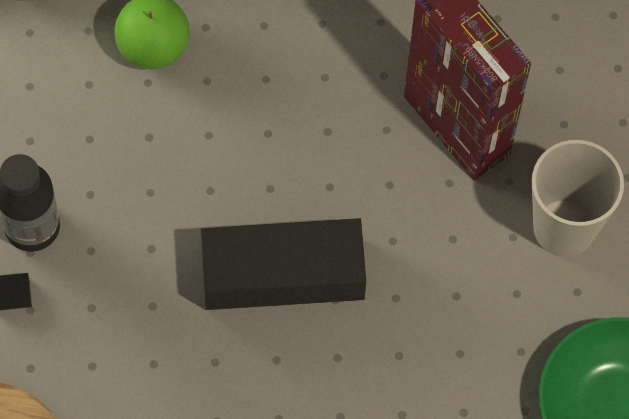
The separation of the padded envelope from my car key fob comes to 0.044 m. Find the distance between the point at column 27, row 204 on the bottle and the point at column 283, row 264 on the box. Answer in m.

approx. 0.21 m

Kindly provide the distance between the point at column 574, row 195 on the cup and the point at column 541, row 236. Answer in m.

approx. 0.05 m

